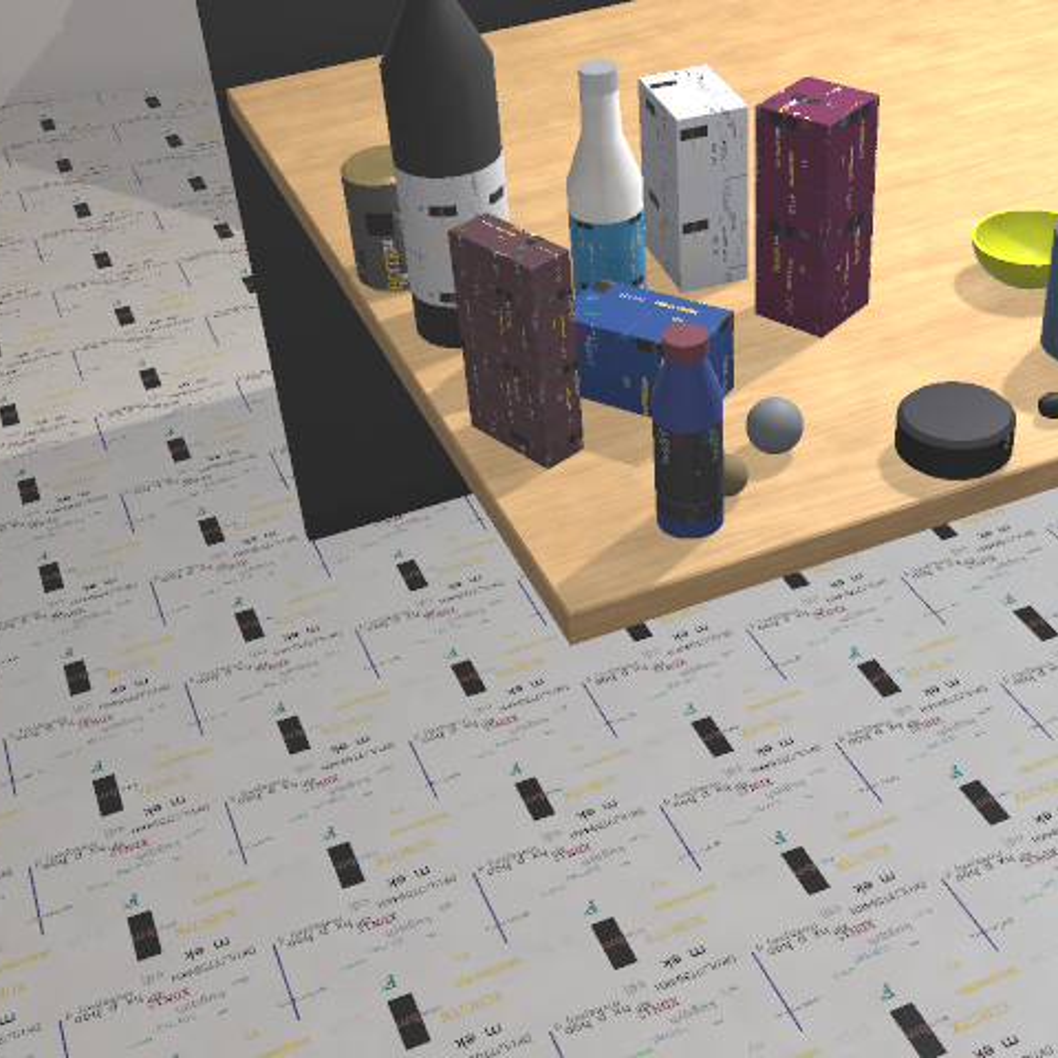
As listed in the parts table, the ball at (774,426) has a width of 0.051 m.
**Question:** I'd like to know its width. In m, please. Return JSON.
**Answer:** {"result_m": 0.051}

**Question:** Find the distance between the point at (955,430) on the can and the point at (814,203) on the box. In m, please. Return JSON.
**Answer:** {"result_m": 0.281}

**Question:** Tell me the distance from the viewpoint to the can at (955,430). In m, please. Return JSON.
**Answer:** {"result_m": 1.45}

